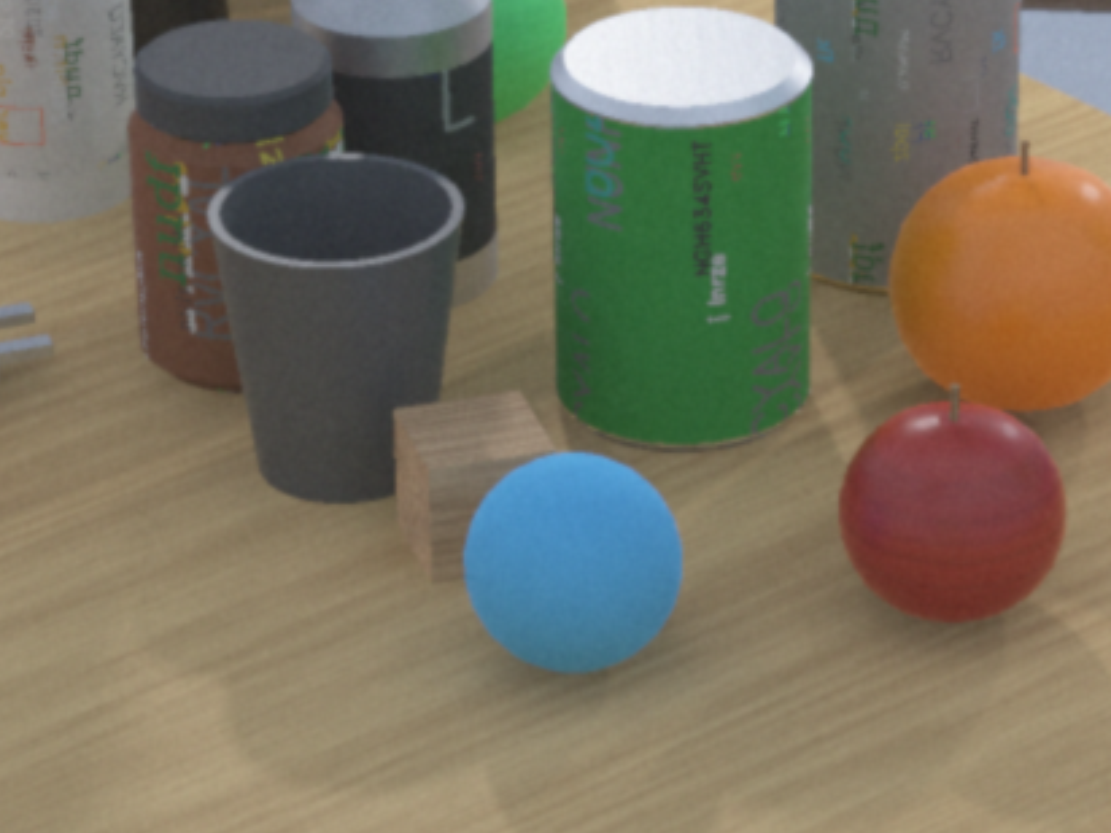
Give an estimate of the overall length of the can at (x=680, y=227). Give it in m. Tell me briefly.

close to 0.13 metres

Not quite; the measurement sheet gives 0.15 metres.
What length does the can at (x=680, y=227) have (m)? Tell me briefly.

It's 0.15 metres long.

